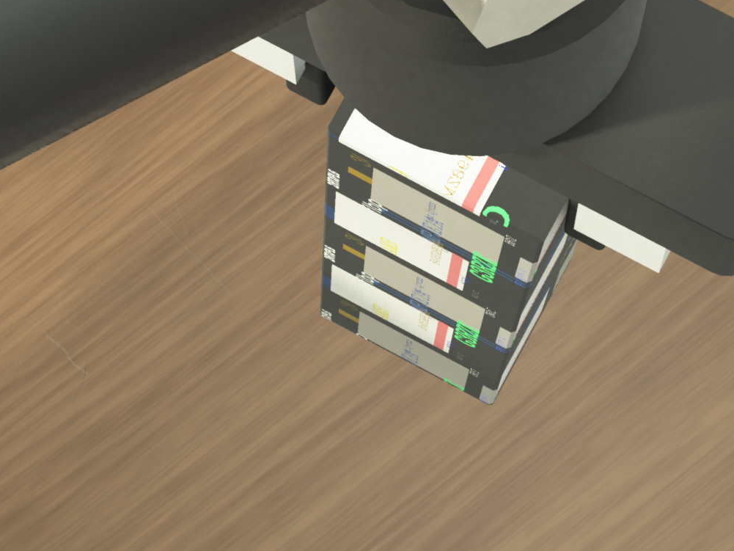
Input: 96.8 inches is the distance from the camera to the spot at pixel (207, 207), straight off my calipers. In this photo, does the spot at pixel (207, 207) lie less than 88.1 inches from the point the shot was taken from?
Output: No.
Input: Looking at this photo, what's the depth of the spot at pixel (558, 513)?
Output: Approximately 95 inches.
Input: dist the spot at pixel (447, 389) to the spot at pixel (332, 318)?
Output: Approximately 51.8 inches.
